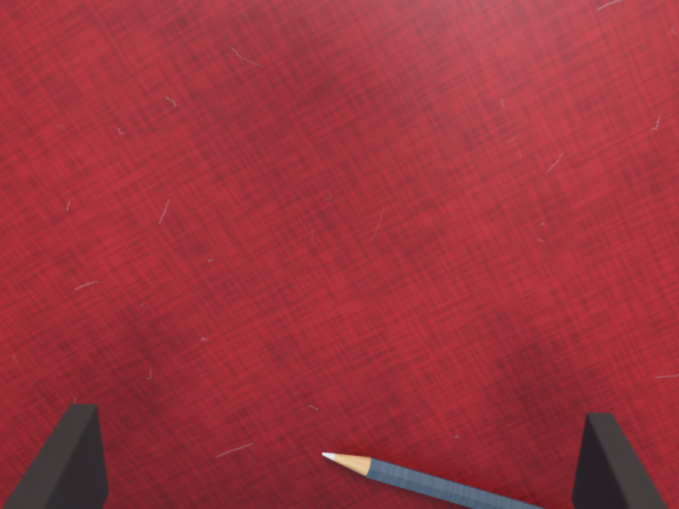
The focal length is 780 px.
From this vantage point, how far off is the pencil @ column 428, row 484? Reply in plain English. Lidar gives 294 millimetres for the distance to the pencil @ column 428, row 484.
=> 294 millimetres.
